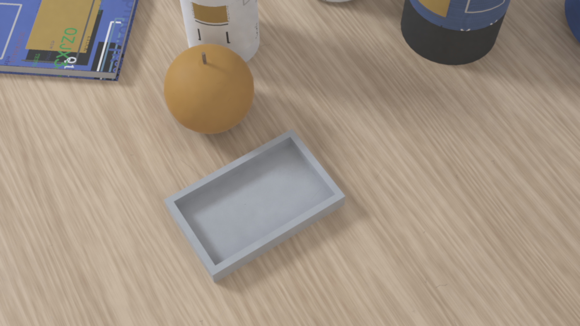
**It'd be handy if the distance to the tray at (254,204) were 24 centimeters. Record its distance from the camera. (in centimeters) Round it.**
50

